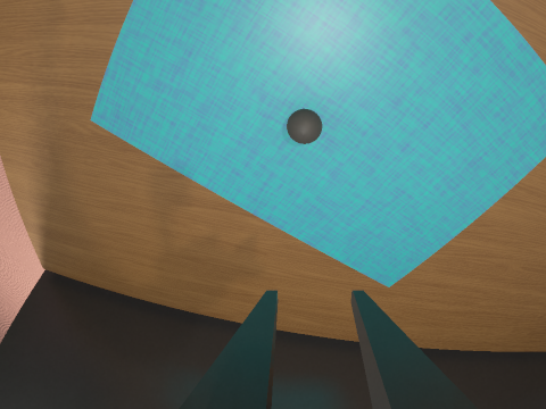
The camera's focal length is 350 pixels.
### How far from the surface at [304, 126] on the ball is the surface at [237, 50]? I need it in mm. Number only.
122

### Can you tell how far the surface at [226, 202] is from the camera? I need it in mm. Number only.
535

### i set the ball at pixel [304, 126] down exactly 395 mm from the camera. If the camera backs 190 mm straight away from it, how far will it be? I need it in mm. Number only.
585

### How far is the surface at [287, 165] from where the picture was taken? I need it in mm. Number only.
478

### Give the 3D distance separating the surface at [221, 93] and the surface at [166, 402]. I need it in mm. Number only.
565

